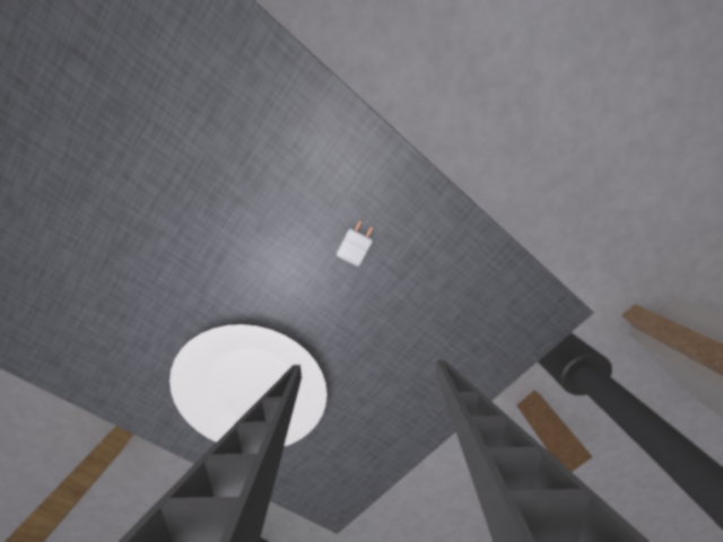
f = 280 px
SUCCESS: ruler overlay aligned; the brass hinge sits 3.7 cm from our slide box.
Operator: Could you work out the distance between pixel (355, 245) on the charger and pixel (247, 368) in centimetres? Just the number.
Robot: 29.5
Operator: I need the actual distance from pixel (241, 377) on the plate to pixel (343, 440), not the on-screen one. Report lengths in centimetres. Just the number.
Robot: 23.9
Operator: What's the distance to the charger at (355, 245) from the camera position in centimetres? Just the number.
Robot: 42
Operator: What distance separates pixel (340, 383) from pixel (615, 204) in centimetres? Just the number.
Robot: 150.6
